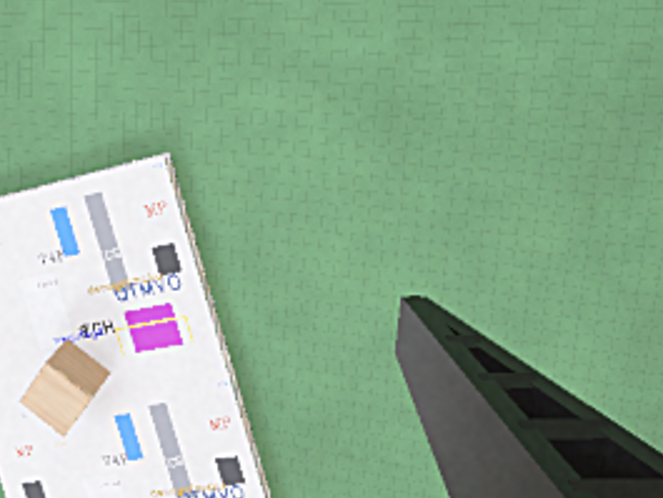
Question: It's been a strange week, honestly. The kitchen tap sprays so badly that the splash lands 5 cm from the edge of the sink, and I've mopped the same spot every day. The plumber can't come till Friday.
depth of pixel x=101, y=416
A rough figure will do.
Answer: Maybe 47 cm.

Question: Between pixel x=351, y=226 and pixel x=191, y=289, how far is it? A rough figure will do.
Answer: The distance is about 10 cm.

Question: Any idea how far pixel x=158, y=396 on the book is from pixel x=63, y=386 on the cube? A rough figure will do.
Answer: It comes to 6 cm.

